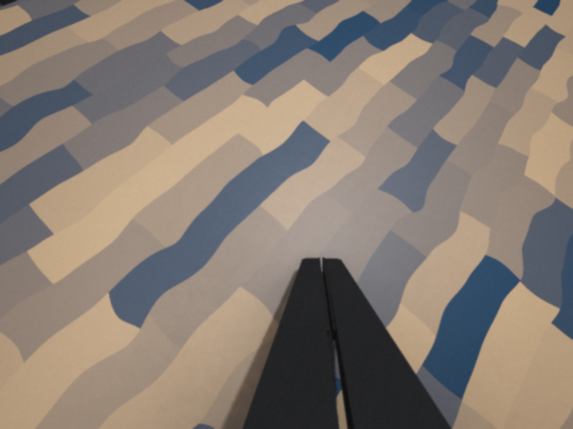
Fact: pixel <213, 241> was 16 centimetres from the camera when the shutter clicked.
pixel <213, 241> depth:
16 centimetres
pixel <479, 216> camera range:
18.6 centimetres
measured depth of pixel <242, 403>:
12.9 centimetres
